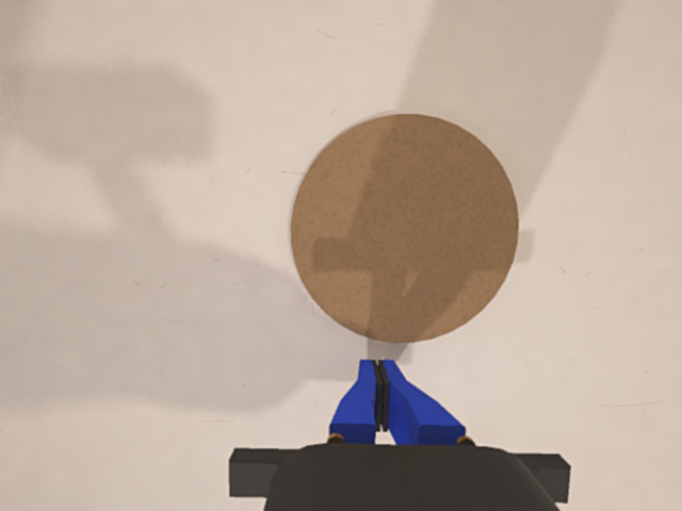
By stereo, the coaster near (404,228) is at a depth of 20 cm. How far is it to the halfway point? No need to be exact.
10 cm
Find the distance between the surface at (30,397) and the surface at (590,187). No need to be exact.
37 cm
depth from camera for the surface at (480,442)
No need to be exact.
23 cm
